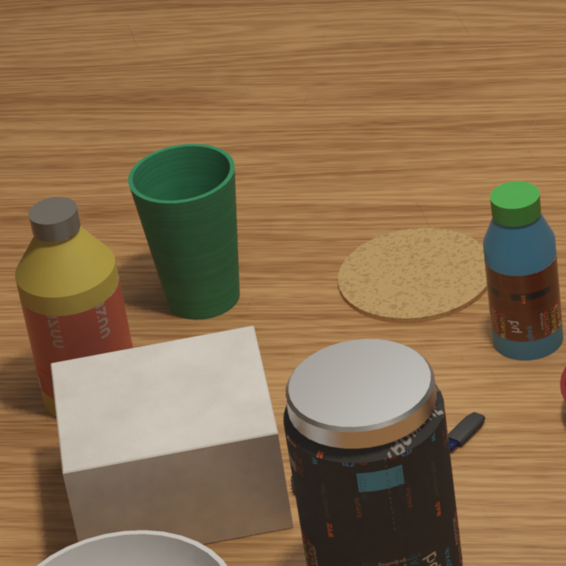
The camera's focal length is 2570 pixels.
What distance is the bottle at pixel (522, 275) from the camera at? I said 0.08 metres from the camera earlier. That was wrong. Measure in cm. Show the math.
True size ≈ 4.3 cm
Edge pixels: (486, 273), (557, 267)
Apparent size = √((557 − 486)² + (273 − 267)²) = 71 px
Depth = focal length × true size ÷ apparent size = 2570 × 4.3 ÷ 71 = 155.6 cm
